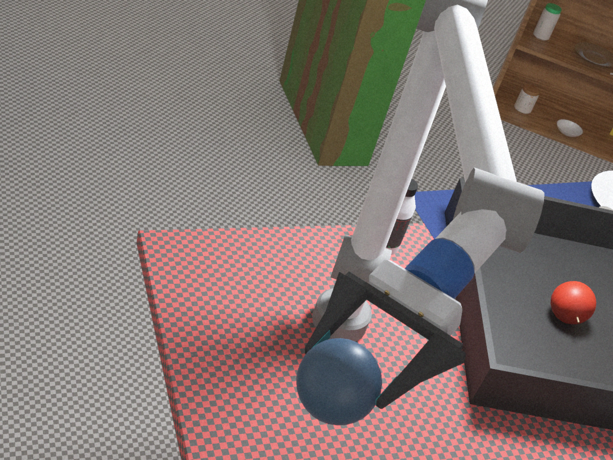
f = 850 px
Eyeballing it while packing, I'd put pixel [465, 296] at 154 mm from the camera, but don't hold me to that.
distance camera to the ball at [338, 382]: 628 mm.
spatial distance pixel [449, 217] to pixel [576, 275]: 225 mm.
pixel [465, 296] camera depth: 1233 mm.
